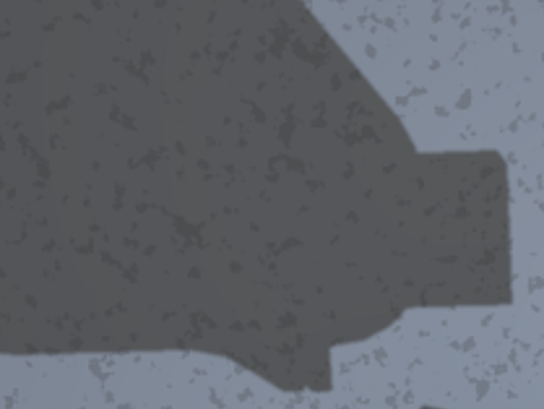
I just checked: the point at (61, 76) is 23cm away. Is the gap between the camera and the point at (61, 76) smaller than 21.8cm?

No.

